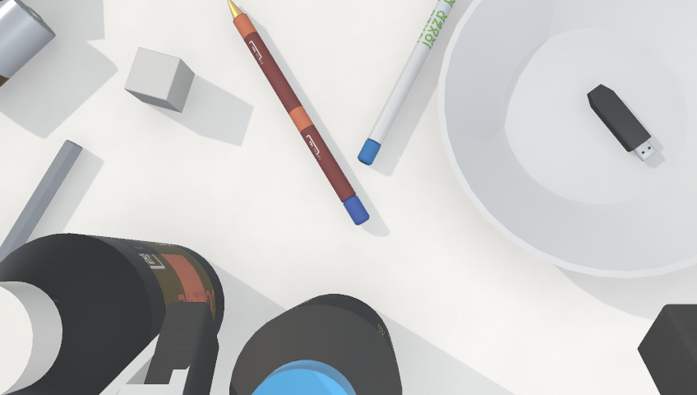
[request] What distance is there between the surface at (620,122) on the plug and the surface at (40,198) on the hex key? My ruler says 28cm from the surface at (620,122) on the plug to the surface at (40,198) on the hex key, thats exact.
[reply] Straight line: 28cm.
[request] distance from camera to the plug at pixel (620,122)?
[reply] 24.9cm.
